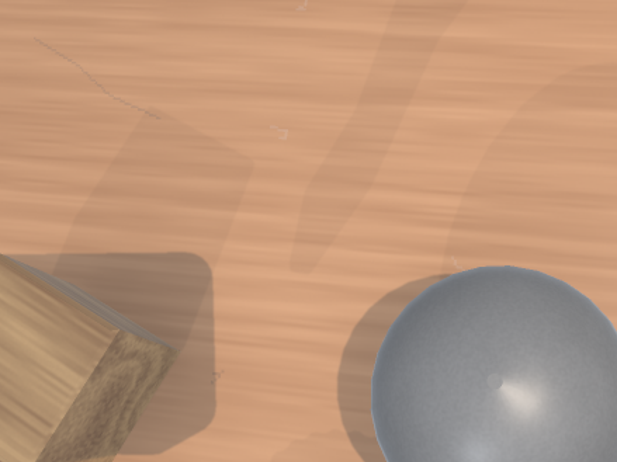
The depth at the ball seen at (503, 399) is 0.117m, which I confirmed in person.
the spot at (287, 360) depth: 0.17m
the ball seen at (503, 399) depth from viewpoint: 0.117m
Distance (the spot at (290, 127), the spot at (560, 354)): 0.086m
